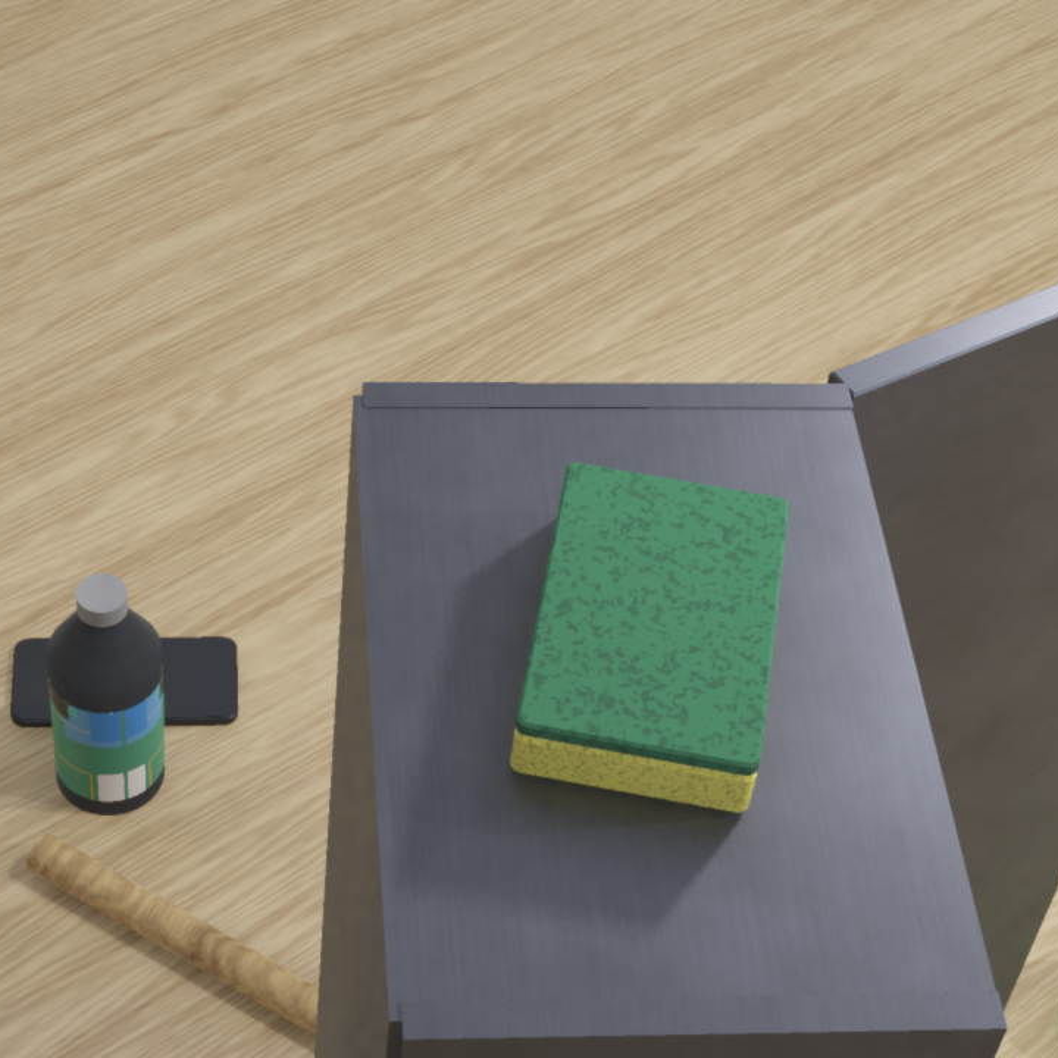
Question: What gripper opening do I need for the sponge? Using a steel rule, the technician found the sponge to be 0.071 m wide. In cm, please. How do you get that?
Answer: Actual size = 7.1 cm (your figure)
There's nothing to calculate: the width is 7.1 cm.
